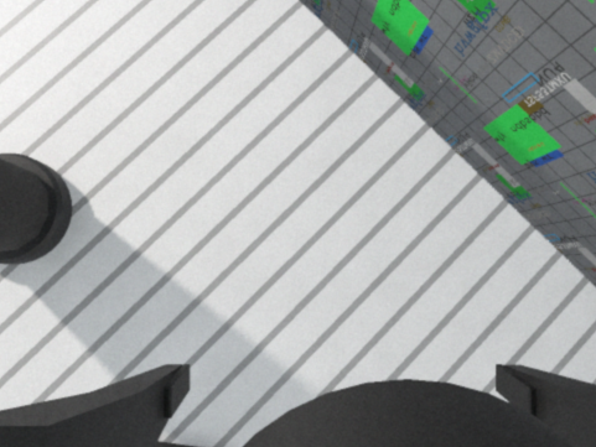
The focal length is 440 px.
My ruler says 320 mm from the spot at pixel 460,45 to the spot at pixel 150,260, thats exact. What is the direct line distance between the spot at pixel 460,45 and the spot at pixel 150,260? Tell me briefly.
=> Straight line: 320 mm.
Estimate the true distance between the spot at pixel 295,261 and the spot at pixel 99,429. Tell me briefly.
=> 213 mm
